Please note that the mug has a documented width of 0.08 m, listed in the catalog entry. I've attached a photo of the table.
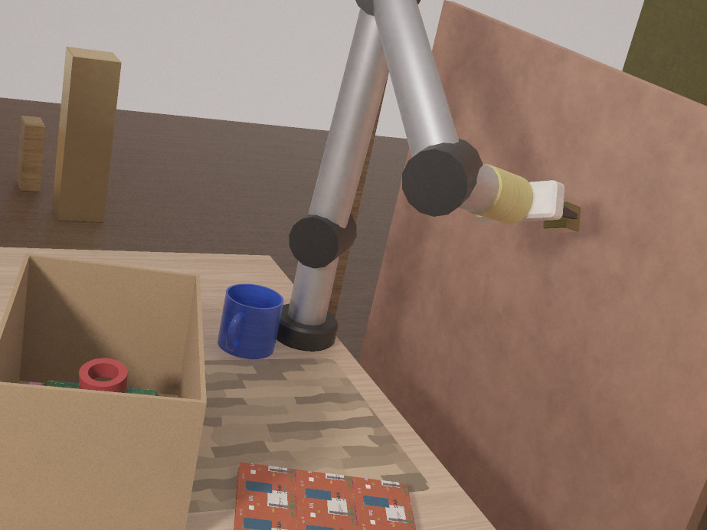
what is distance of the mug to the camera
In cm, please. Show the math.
Physical span ~ 8.0 cm (your figure)
Edge pixels: (221, 316), (278, 326)
Span in pixels = sqrt((278 - 221)**2 + (326 - 316)**2) = 58 px
Focal length ~ 970 px
Distance from the camera = focal length * physical span / span in pixels = 970 * 8.0 / 58 = 133.8 cm
